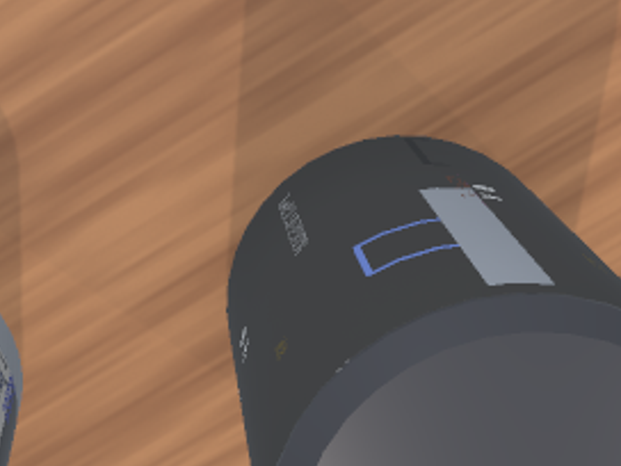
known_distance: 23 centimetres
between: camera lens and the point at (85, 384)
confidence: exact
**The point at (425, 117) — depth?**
The depth of the point at (425, 117) is 22.3 centimetres.

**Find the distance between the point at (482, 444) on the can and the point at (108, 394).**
In the real scene, the point at (482, 444) on the can and the point at (108, 394) are separated by 9.5 centimetres, point to point.

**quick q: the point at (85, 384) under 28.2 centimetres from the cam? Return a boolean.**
true

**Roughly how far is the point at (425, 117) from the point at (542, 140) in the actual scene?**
The point at (425, 117) and the point at (542, 140) are 1.9 centimetres apart.

